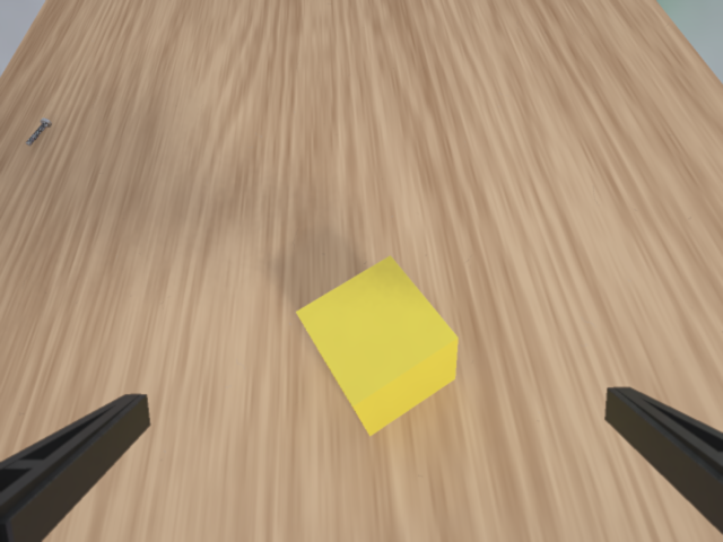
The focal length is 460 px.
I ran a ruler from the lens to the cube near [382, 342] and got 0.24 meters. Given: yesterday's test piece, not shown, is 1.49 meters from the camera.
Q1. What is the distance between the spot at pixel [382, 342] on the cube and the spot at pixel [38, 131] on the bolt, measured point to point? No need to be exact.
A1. 0.47 meters.

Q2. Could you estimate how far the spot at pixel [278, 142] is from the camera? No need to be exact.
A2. 0.43 meters.

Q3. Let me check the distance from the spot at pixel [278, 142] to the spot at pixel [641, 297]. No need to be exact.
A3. 0.32 meters.

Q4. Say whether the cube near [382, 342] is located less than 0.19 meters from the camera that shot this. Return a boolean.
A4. False

